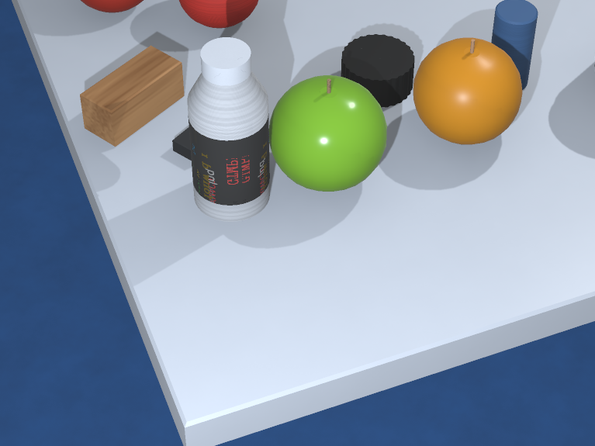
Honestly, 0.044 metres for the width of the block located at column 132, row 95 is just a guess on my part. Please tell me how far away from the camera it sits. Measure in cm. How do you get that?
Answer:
Actual span ≈ 4.2 cm
Endpoints: (115, 70), (151, 120)
Span in the image = sqrt((151 - 115)^2 + (120 - 70)^2) = 62 px
Focal length ≈ 1370 px
Depth = focal length * actual span / span in the image = 1370 * 4.2 / 62 = 92.8 cm
